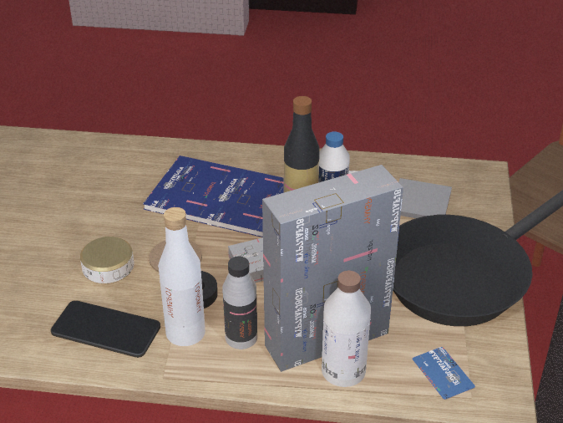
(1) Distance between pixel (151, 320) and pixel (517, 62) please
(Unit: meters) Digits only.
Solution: 2.85
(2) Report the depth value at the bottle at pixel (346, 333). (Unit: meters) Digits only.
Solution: 1.25
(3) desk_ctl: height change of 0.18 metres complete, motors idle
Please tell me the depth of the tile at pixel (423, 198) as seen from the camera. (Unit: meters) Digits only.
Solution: 1.64
